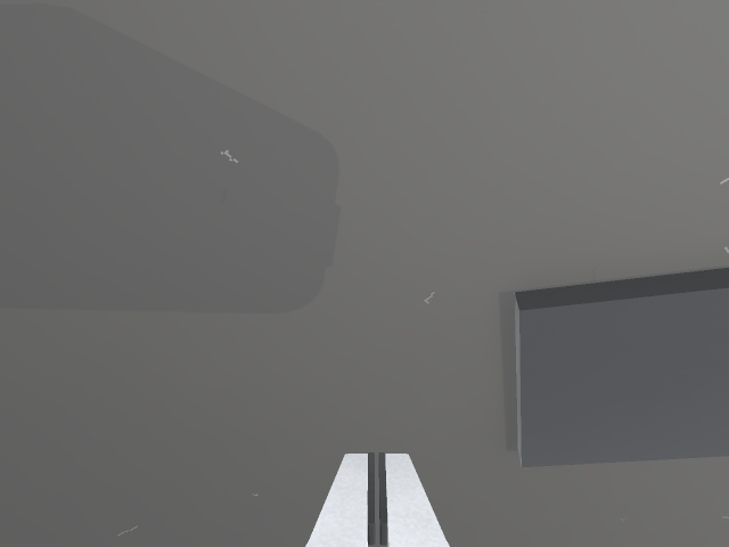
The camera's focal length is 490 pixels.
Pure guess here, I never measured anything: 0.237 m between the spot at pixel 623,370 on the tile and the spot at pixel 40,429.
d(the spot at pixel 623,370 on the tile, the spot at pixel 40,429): 0.261 m
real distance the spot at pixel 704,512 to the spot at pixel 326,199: 0.267 m
